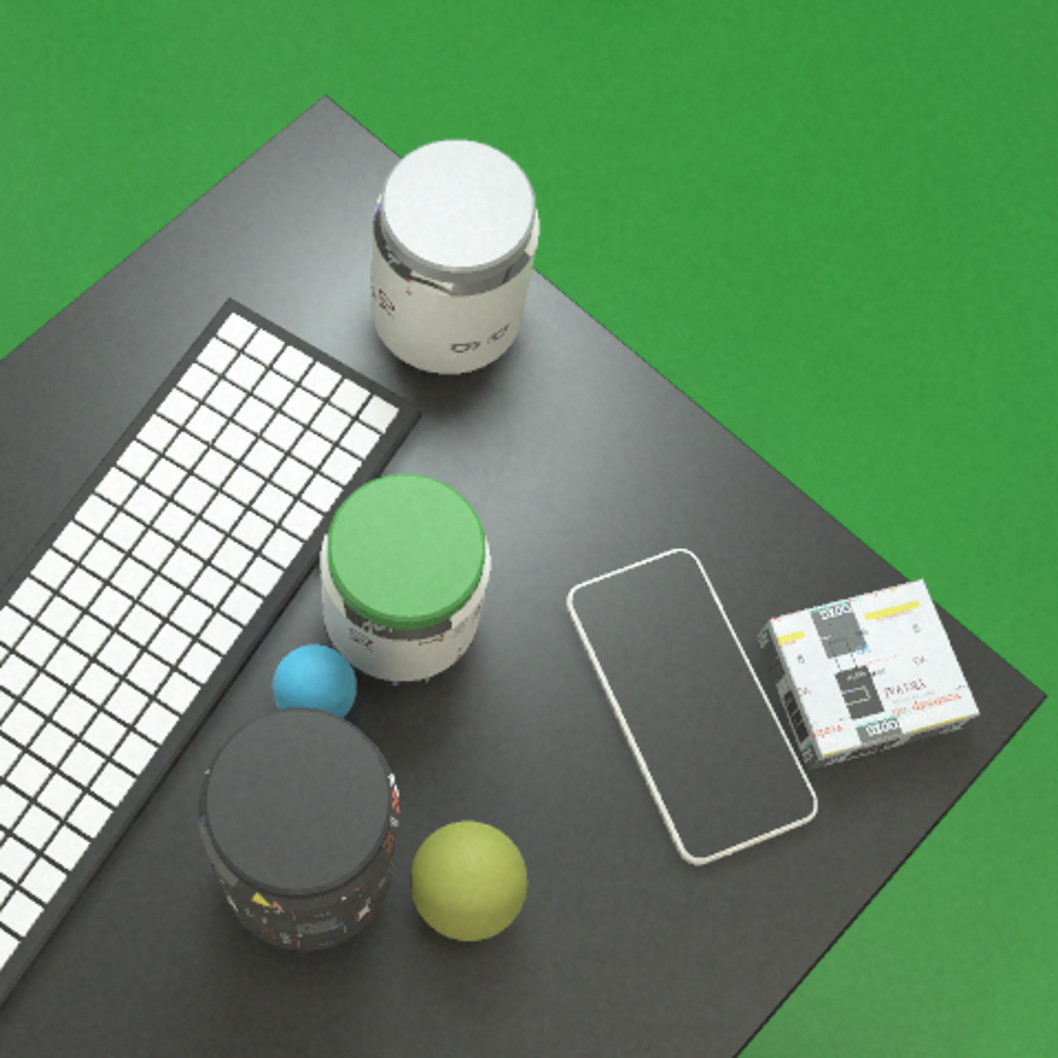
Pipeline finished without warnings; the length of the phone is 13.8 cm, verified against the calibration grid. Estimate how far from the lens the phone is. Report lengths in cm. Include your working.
True size ≈ 13.8 cm (your figure)
Opposite edges: (628, 567), (755, 843)
Apparent size = √((755 - 628)² + (843 - 567)²) = 304 px
Focal length ≈ 1640 px
Distance from the camera = focal length × true size / apparent size = 1640 × 13.8 / 304 = 74.4 cm
